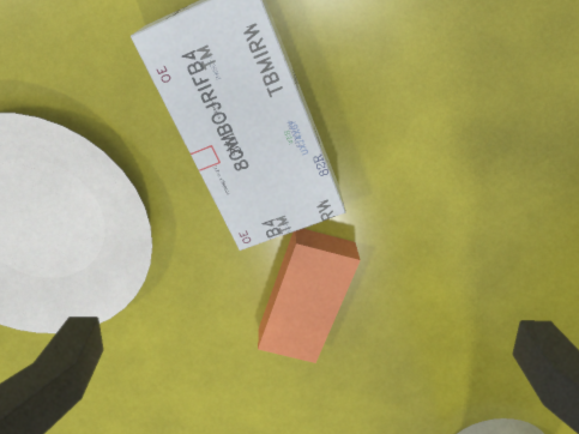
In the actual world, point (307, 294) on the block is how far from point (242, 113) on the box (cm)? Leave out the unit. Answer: 13.6
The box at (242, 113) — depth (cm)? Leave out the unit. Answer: 29.3
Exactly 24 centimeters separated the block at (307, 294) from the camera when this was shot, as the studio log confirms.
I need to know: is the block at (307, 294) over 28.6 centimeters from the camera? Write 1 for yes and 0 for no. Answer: 0
